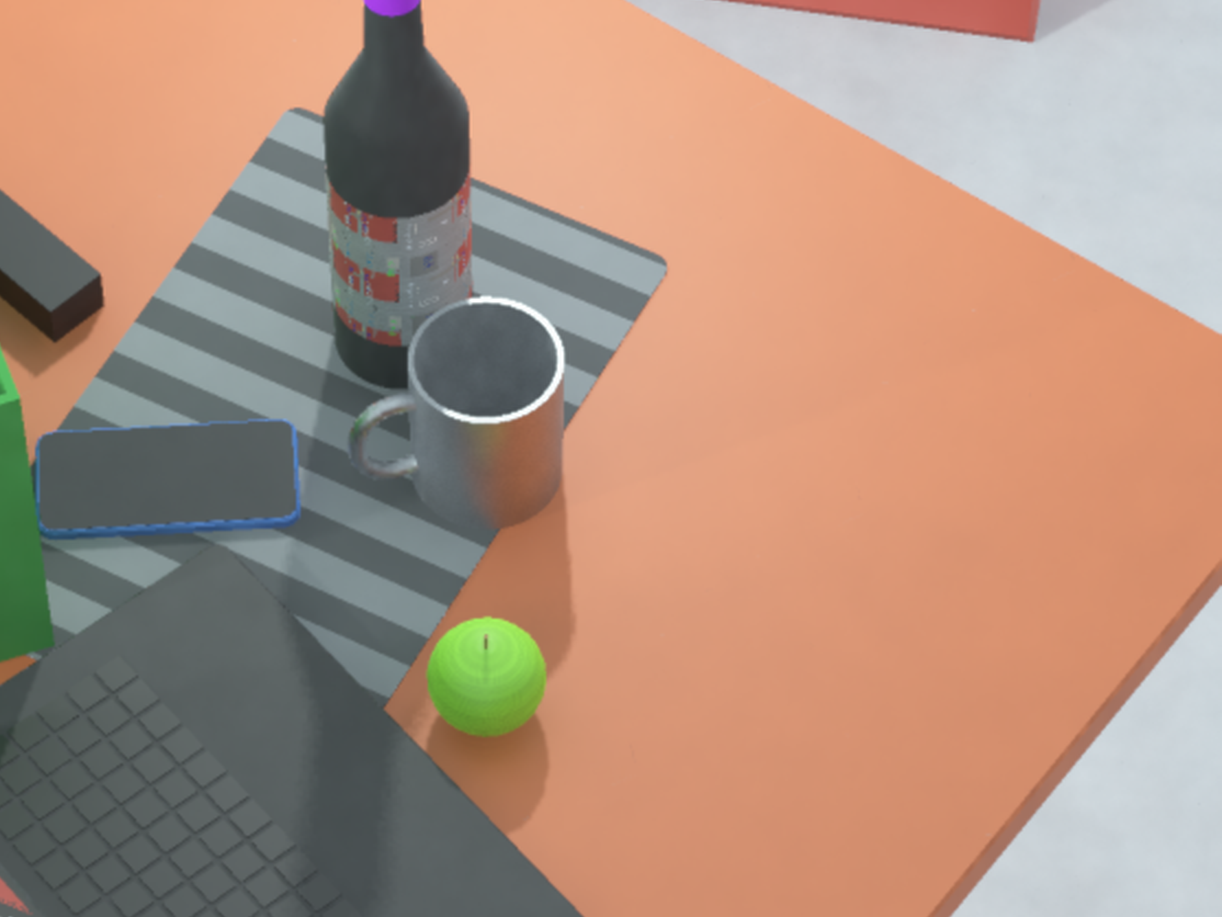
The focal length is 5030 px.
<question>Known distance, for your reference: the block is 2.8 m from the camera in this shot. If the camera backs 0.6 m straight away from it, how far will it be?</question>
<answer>3.4 m</answer>
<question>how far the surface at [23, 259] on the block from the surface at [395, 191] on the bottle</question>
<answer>0.27 m</answer>
